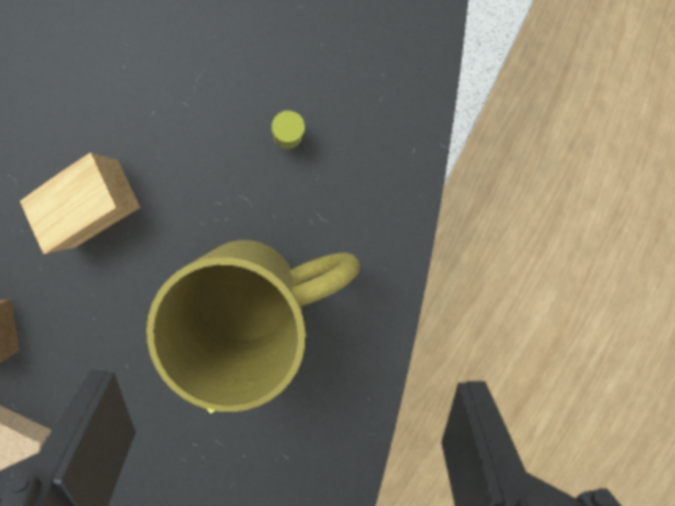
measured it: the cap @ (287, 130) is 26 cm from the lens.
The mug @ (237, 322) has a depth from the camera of 29.3 cm.
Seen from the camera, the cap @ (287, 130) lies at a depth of 26 cm.
